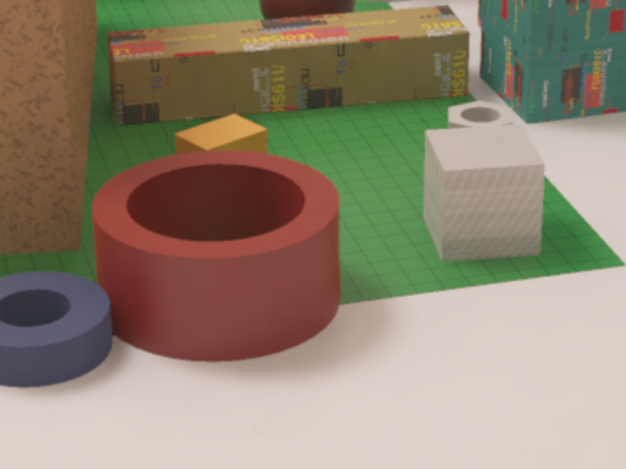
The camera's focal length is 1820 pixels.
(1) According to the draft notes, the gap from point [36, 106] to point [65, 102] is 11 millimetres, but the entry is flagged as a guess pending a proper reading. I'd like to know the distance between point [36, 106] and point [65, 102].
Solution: 13 millimetres
